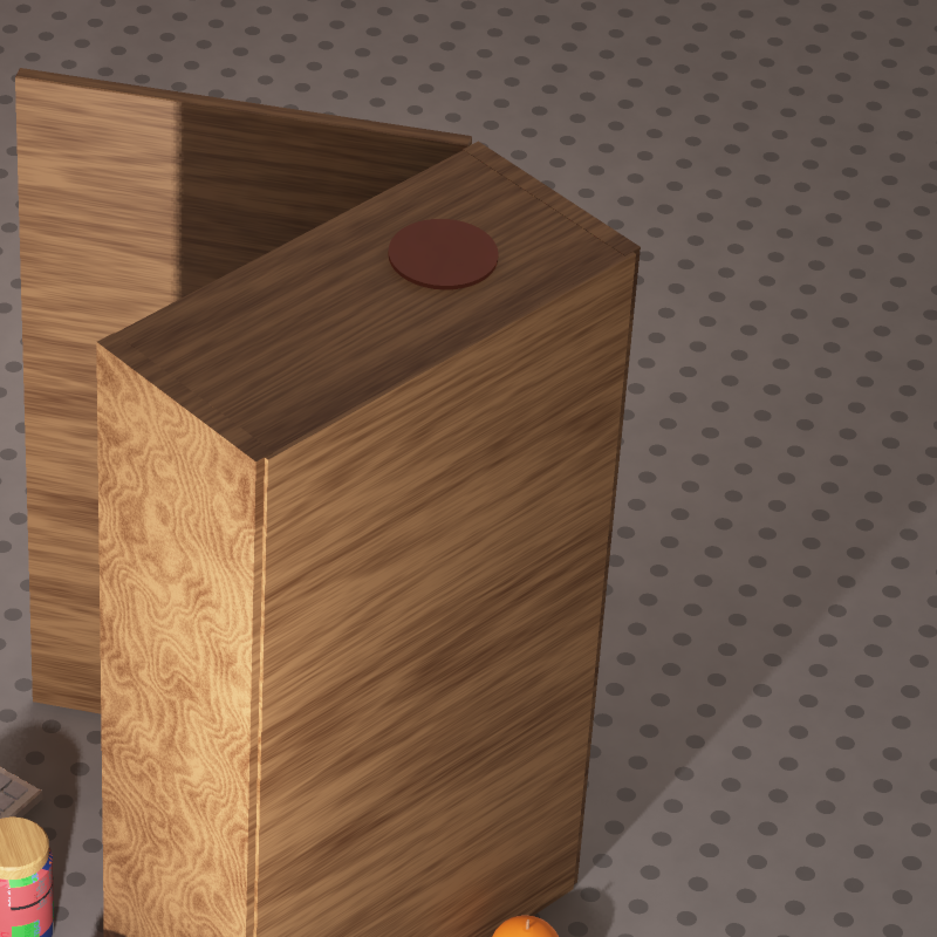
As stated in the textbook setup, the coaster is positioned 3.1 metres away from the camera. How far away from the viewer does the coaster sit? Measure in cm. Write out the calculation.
Distance from the camera ≈ 310.0 cm (given)
So the depth is 310.0 cm.
